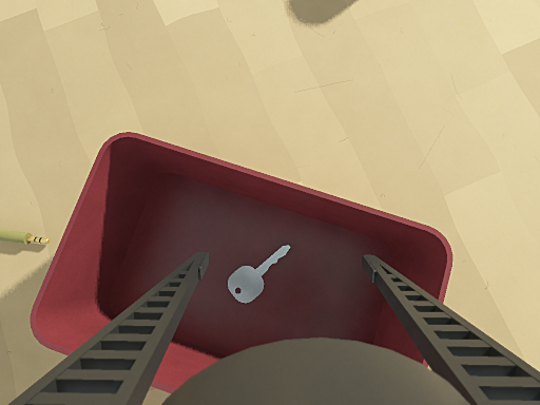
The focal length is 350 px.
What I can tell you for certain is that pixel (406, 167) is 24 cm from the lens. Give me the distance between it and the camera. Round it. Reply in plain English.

It's 24 cm, as stated.

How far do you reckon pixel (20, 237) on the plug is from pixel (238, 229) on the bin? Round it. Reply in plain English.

It comes to 14 cm.

